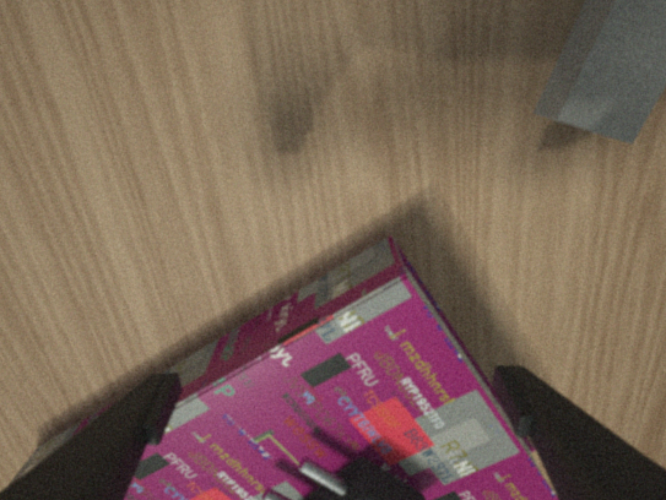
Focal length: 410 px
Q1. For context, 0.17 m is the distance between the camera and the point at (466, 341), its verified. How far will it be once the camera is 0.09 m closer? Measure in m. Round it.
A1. 0.08 m.

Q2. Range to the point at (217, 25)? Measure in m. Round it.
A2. 0.12 m.

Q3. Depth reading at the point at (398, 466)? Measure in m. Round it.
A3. 0.16 m.

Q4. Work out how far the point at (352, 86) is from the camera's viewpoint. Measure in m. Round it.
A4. 0.13 m.

